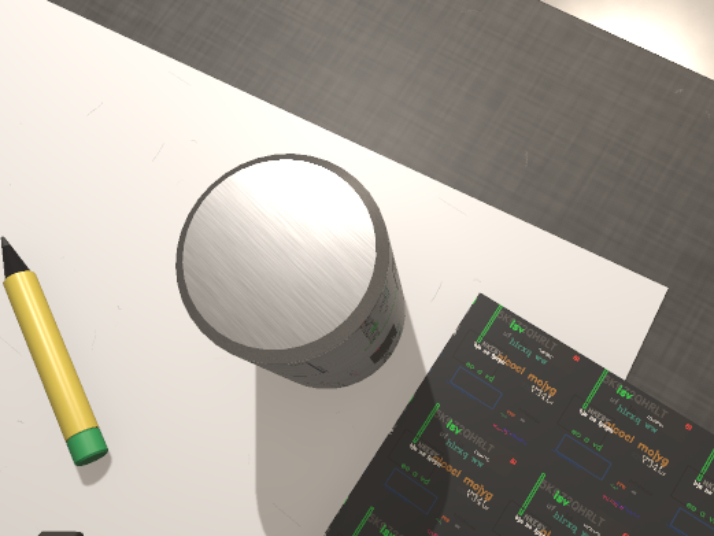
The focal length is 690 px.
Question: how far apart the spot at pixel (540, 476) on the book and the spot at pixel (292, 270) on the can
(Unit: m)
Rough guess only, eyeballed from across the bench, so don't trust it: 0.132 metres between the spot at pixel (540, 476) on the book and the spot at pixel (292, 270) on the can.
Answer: I get 0.15 metres.

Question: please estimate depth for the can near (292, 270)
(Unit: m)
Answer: I'd estimate 0.23 metres.

